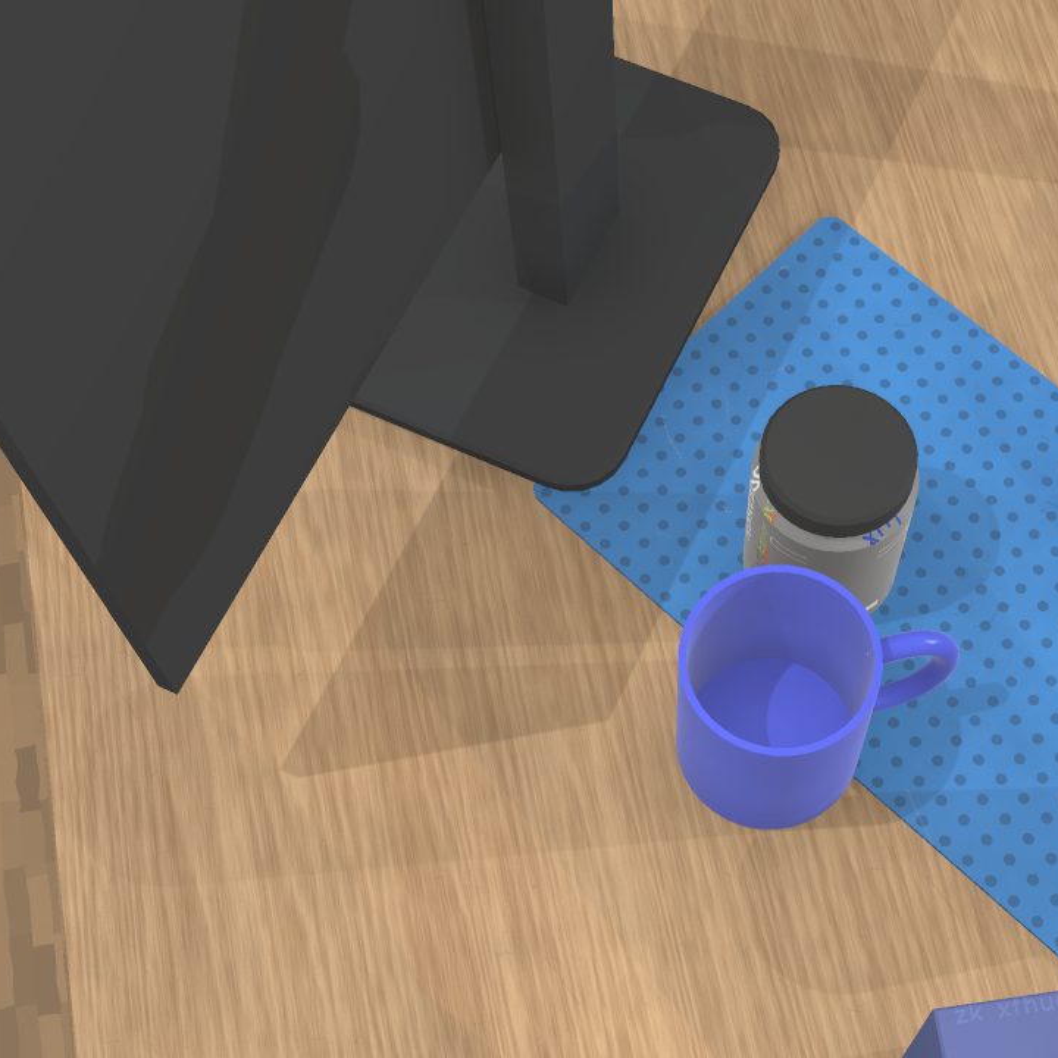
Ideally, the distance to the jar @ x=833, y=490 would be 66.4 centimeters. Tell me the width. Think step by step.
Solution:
Depth ≈ 74.1 cm
Endpoints: (751, 469), (911, 513)
Size in the image = sqrt((911 - 751)^2 + (513 - 469)^2) = 166 px
Focal length ≈ 1950 px
Real size = depth * size in the image / focal length = 74.1 * 166 / 1950 = 6.3 cm
